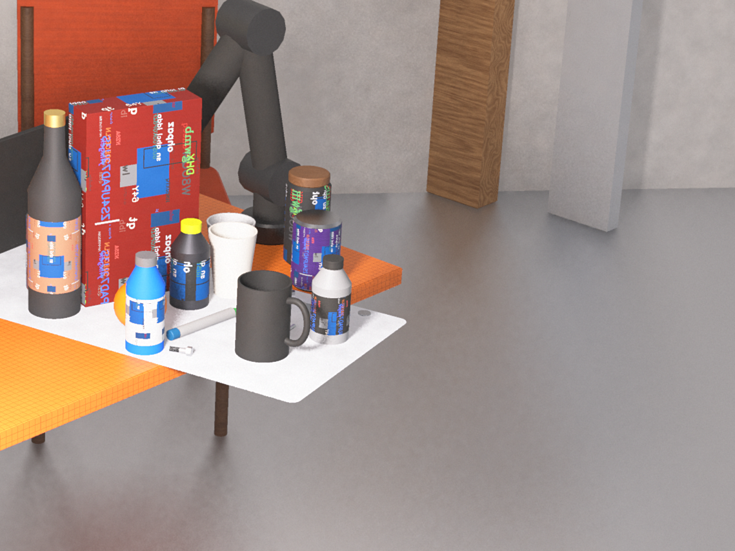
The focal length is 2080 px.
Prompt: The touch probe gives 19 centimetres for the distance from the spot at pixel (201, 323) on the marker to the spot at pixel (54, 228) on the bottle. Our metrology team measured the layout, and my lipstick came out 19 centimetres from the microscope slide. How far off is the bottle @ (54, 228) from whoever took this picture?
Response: The camera is 226 centimetres from the bottle @ (54, 228).

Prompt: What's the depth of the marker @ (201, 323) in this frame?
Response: 228 centimetres from the camera.

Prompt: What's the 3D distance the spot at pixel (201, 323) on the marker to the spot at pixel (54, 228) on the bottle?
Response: From what you told me, 19 centimetres.

